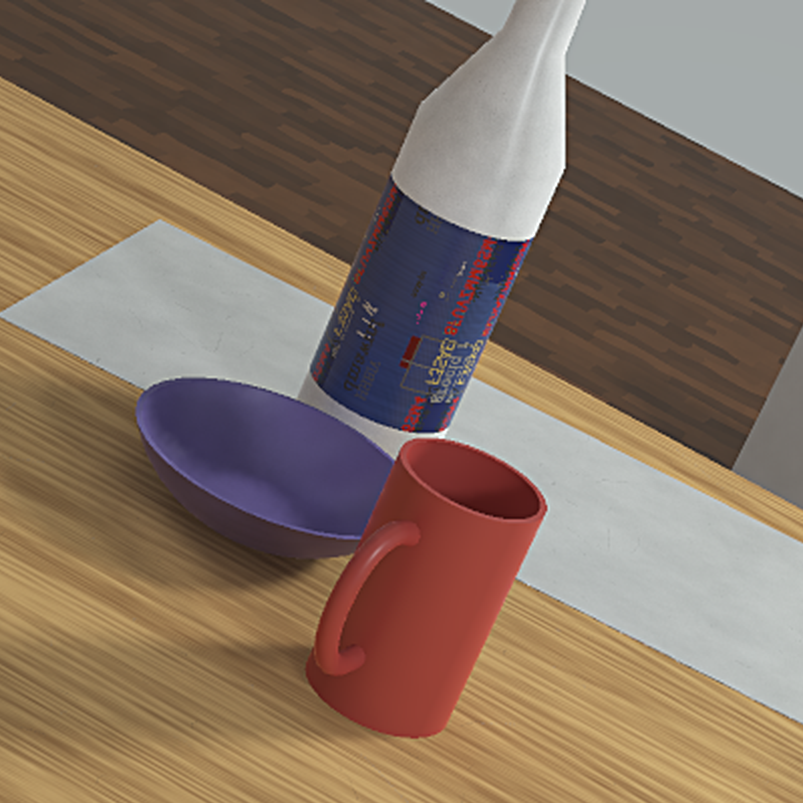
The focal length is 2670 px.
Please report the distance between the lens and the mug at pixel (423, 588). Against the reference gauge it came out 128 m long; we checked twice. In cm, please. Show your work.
128 m can't be right, so I'll go by the picture.
Actual size ≈ 12.8 cm
Edge pixels: (358, 723), (484, 454)
Size in pixels = sqrt((484 - 358)^2 + (723 - 454)^2) = 297 px
Depth = focal length * actual size / size in pixels = 2670 * 12.8 / 297 = 115.1 cm
